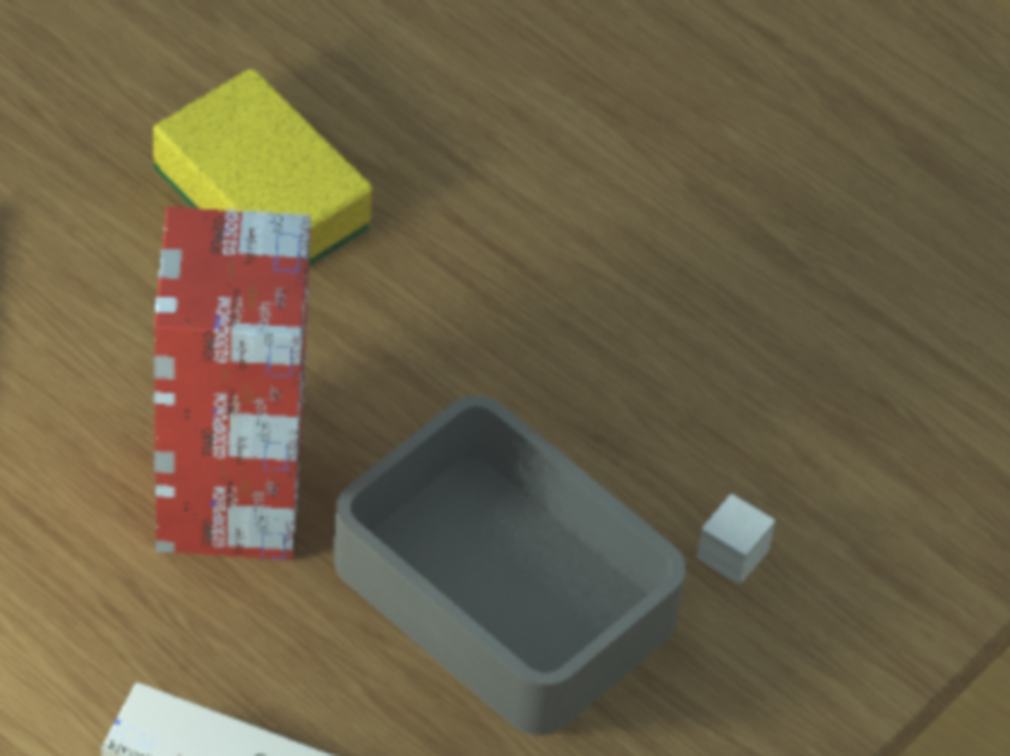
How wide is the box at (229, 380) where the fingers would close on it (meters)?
0.07m

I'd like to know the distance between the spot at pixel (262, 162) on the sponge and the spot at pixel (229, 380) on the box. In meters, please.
0.27m

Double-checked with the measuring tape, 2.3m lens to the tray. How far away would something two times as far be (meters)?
4.6m

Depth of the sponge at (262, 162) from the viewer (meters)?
2.39m

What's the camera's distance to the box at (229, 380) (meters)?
2.17m

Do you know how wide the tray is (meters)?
0.17m

